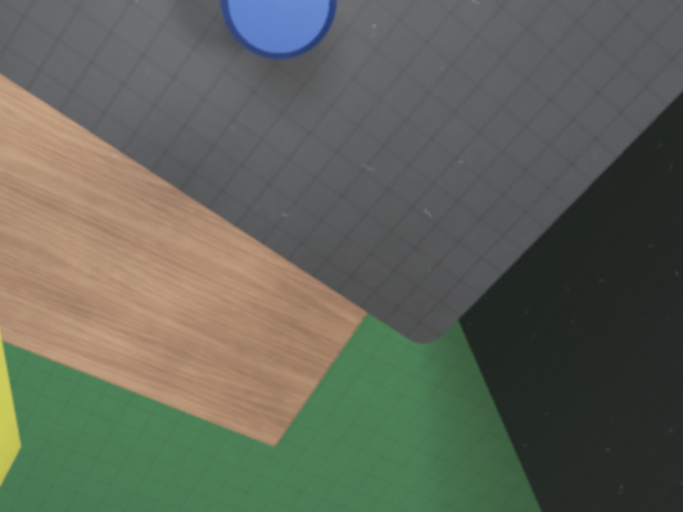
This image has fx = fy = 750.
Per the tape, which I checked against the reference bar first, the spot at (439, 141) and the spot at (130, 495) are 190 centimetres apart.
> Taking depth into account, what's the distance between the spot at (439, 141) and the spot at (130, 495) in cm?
190 centimetres
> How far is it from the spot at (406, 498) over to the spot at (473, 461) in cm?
Approximately 24 centimetres
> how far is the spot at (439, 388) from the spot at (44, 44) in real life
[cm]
Approximately 172 centimetres
